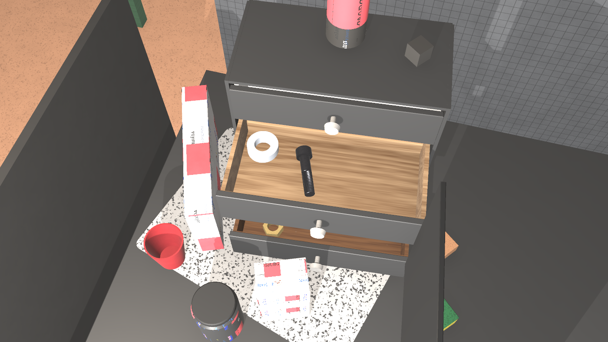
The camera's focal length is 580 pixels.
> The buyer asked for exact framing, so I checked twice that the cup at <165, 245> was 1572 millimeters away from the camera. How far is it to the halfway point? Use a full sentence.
That comes to 786 millimeters.
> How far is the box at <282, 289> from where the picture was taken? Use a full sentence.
Seen from the camera, the box at <282, 289> lies at a depth of 1315 millimeters.
